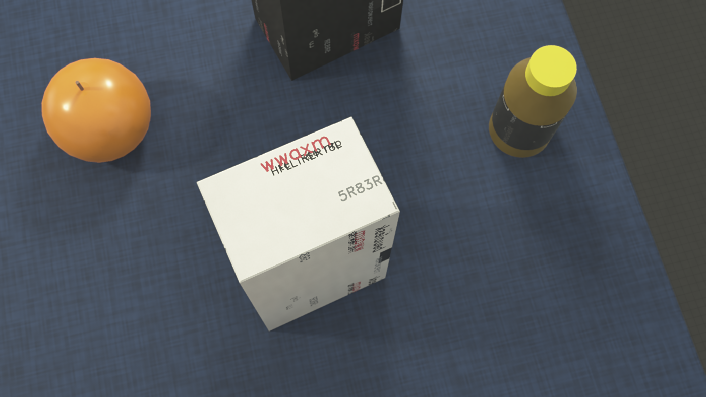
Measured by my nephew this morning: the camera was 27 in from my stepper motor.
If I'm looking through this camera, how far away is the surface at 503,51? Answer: 24.1 in.
